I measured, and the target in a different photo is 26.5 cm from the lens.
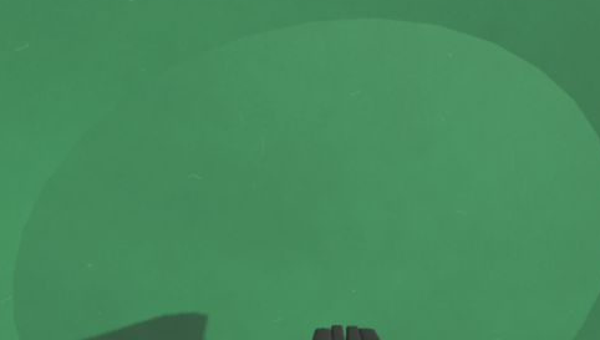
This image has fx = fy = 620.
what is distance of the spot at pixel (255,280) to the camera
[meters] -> 0.156 m.
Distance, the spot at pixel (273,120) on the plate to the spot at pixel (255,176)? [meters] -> 0.015 m.
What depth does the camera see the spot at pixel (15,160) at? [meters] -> 0.124 m.
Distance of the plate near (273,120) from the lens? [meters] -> 0.133 m.
